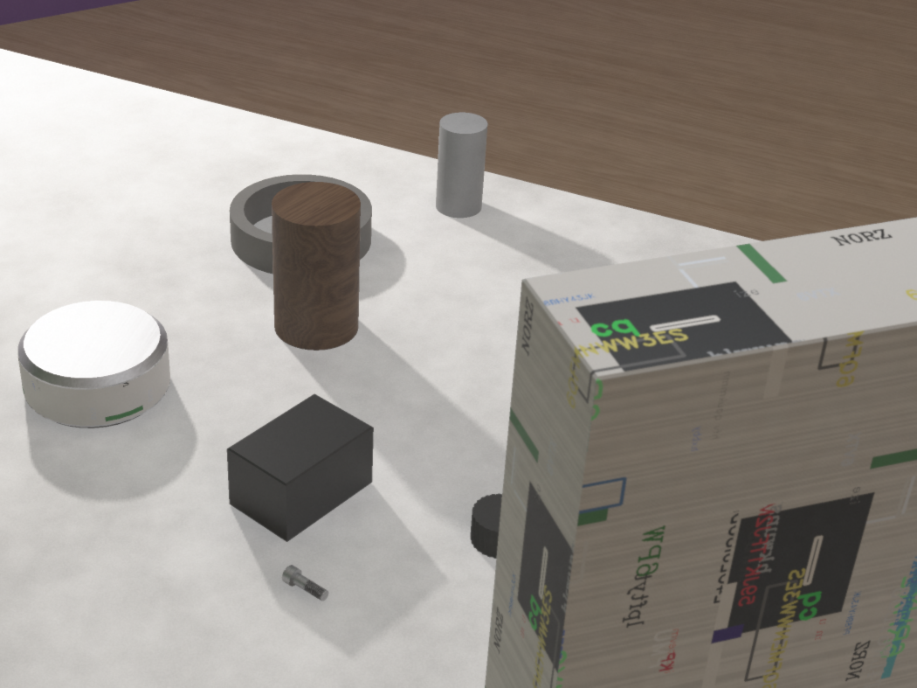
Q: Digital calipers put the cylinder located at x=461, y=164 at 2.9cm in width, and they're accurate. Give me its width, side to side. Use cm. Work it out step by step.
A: Actual span ≈ 2.9 cm (from the question)
There's nothing to calculate: the width is 2.9 cm.
